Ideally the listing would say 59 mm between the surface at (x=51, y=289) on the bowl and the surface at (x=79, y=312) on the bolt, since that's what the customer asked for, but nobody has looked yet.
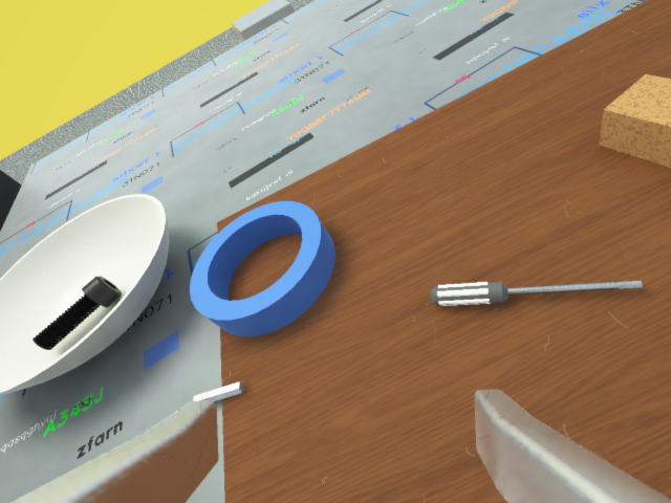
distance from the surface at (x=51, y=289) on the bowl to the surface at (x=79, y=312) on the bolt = 76 mm
